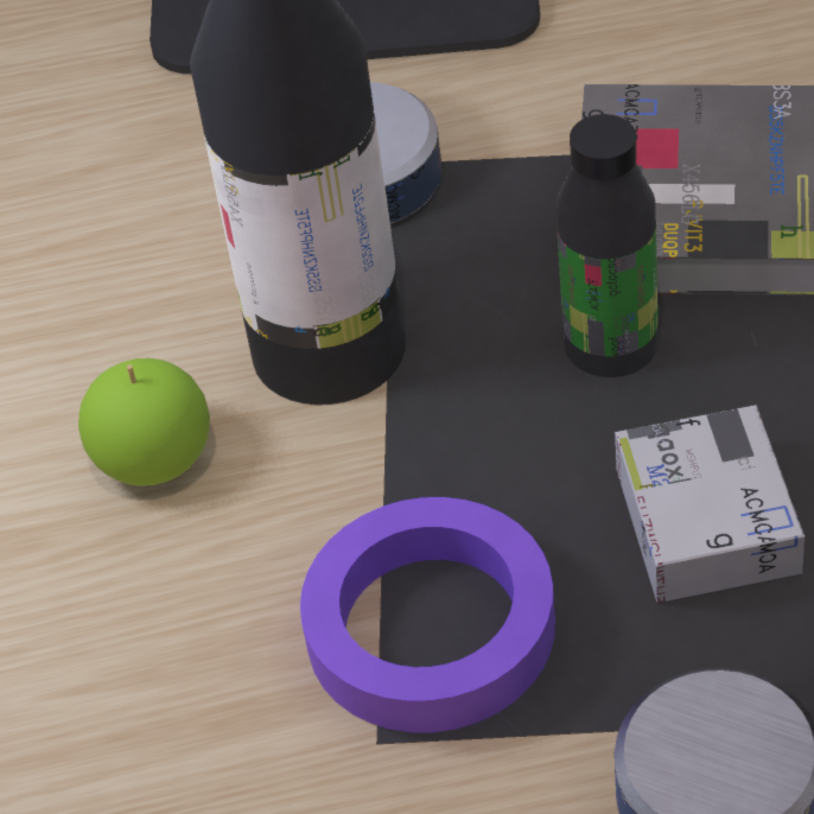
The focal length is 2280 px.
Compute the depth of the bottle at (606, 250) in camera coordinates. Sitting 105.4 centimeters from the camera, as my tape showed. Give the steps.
Distance from the camera = 105.4 cm (from the question)
No estimate is needed, so the answer is 105.4 cm.
